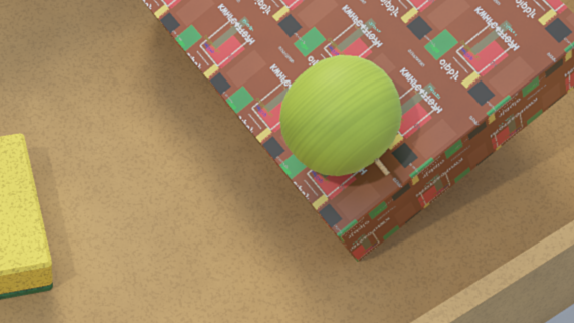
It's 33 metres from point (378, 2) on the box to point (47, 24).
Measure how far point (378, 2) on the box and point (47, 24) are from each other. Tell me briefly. I think there's been a mix-up: it looks like 0.22 metres, not 33 metres.
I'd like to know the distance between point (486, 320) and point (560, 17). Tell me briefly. Around 0.173 metres, point to point.
